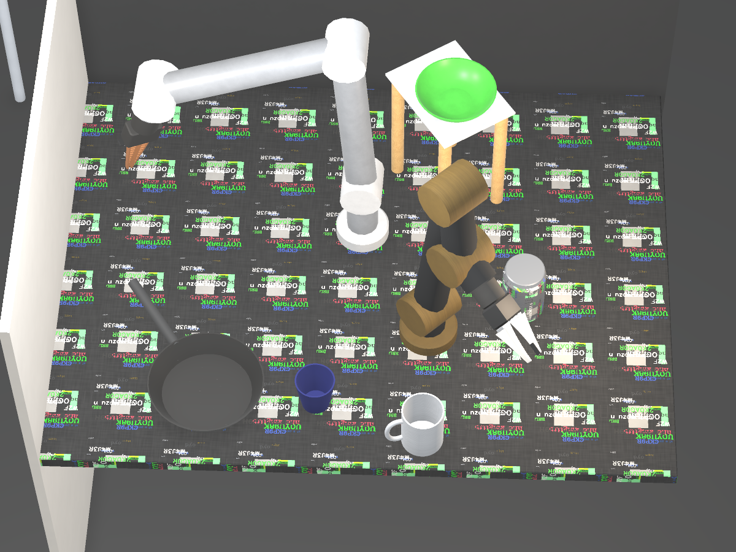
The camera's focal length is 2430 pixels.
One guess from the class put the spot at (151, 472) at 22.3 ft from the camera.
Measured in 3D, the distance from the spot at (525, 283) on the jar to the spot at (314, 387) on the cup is 1.6 ft.
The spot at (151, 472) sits 18.9 ft from the camera.
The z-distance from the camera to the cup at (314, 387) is 16.4 ft.
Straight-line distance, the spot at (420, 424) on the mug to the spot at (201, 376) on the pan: 1.5 ft.
